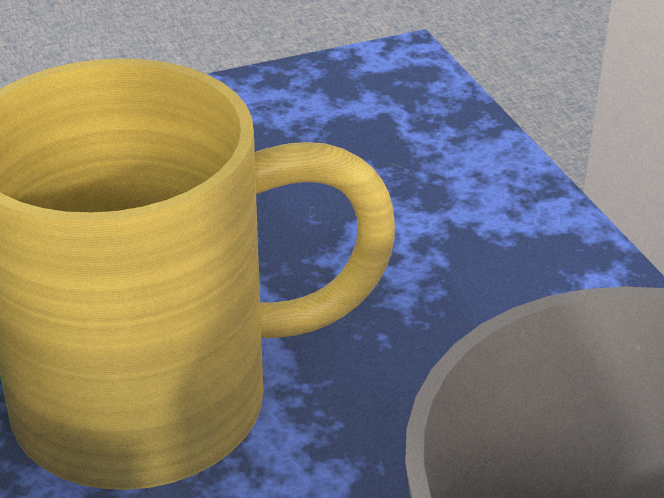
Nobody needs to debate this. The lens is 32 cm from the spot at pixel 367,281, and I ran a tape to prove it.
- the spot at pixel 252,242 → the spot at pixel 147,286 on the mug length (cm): 3.2
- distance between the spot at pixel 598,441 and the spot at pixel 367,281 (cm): 9.2
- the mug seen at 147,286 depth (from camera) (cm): 27.4
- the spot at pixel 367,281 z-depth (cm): 32
